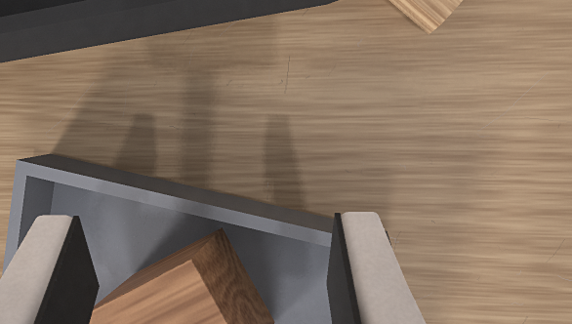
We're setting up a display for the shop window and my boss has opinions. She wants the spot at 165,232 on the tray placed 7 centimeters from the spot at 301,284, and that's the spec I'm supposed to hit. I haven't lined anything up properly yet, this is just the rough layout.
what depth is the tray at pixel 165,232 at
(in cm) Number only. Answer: 28.1
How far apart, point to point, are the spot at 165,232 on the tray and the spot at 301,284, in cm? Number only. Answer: 7.6
